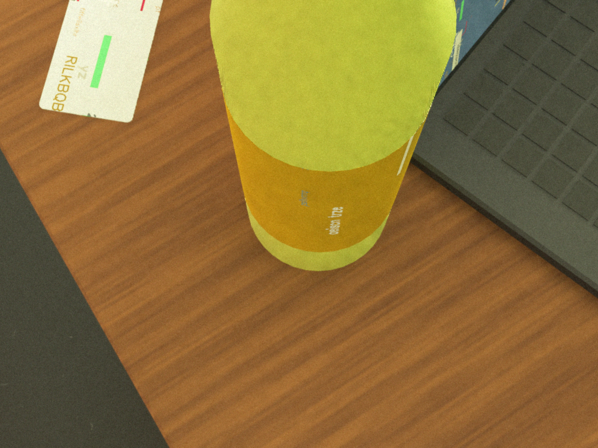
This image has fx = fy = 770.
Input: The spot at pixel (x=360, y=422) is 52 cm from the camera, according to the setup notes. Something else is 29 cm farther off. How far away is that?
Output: 81 cm.
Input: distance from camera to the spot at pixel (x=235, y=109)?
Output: 34.2 cm.
